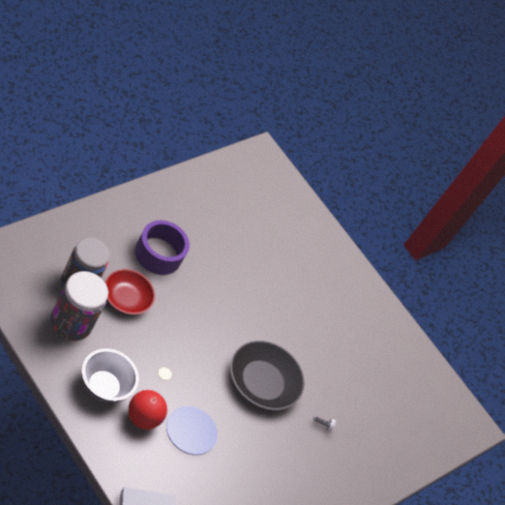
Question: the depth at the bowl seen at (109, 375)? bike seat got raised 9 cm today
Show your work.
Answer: Physical size ~ 9.7 cm
Endpoints: (82, 375), (137, 375)
Size in pixels = 137 - 82 = 55 px
Focal length ~ 1340 px
Distance from the camera = focal length * physical size / size in pixels = 1340 * 9.7 / 55 = 236.3 cm
